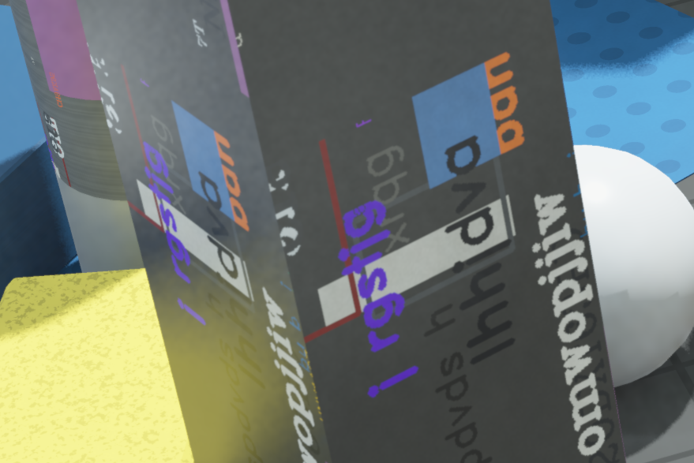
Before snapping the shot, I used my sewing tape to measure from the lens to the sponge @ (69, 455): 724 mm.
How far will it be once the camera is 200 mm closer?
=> 524 mm.
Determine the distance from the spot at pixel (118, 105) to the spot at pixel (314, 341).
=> 68 mm.
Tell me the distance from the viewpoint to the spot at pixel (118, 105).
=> 650 mm.
